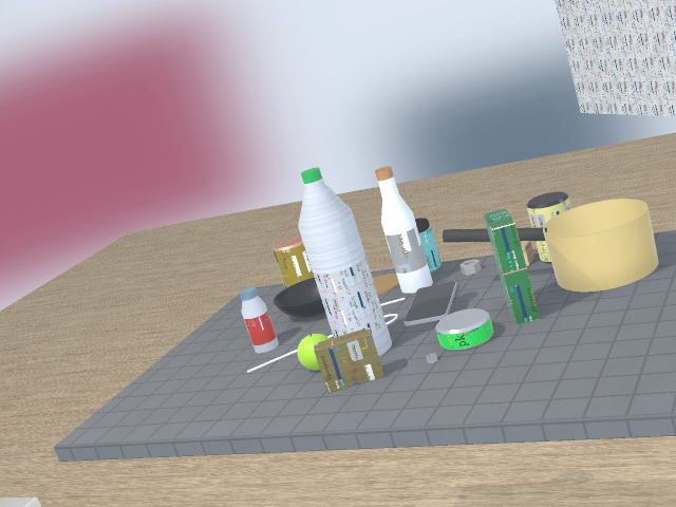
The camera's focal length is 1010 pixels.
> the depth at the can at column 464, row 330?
5ft.
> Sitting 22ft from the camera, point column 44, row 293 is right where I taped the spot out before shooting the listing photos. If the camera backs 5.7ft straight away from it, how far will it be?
27.7ft.
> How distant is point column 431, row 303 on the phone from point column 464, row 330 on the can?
0.7ft.
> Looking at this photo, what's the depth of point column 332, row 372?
4.9ft.
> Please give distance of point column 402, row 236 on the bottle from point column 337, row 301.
0.9ft.
